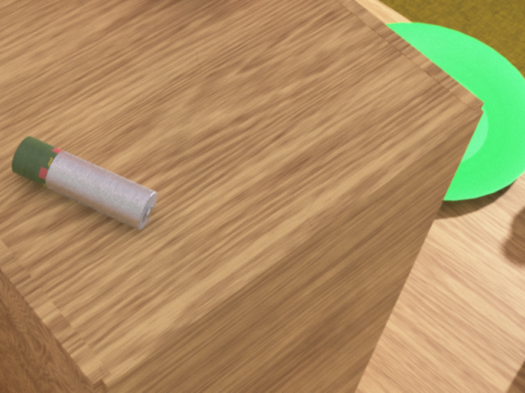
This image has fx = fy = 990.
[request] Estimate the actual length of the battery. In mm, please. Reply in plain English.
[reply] Around 67 mm, longest side.
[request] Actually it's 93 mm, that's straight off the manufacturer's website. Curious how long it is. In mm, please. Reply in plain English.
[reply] 93 mm end to end.
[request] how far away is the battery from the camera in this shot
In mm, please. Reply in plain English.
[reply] The camera is 597 mm from the battery.
